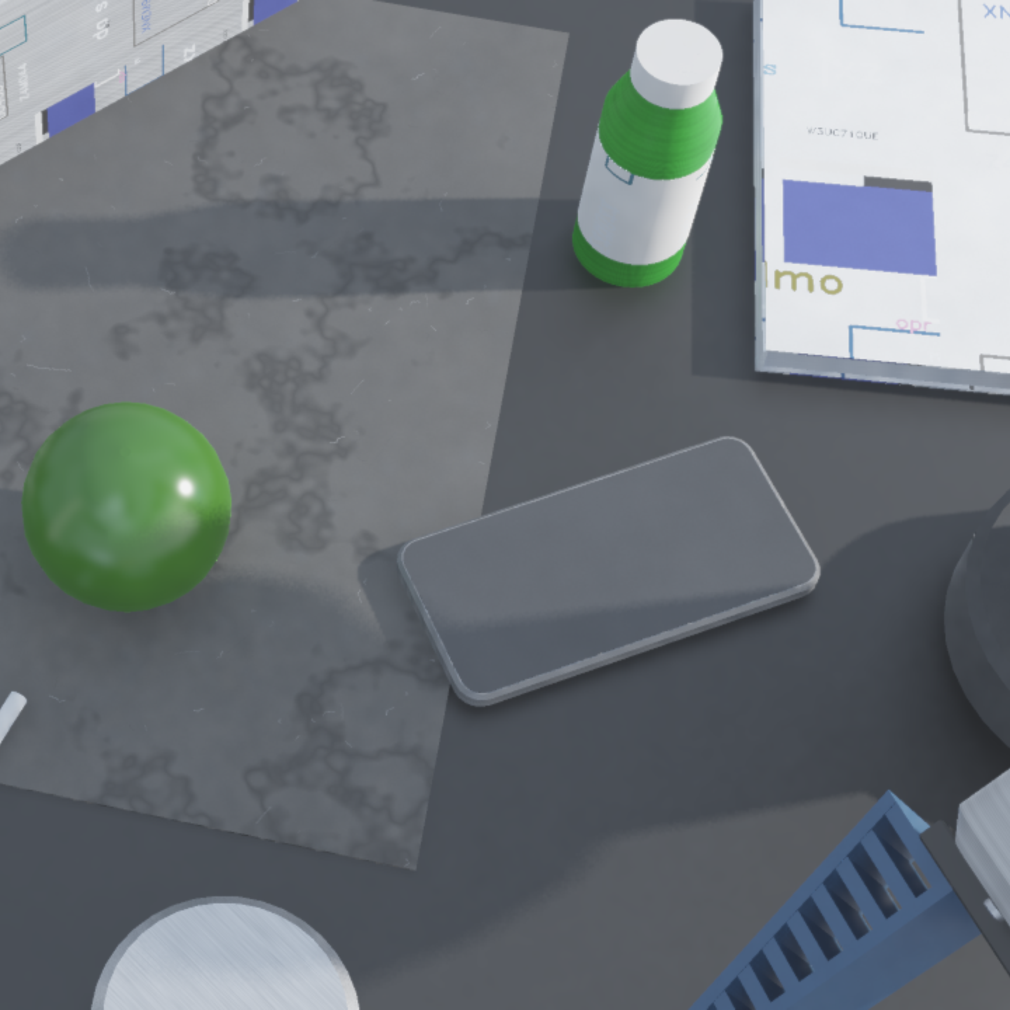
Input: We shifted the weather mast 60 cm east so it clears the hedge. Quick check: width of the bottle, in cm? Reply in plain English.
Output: The bottle: about 4 cm.
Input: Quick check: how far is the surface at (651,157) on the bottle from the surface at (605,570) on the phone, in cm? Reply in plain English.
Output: ~15 cm
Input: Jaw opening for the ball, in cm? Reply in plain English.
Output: That'd be about 7 cm.
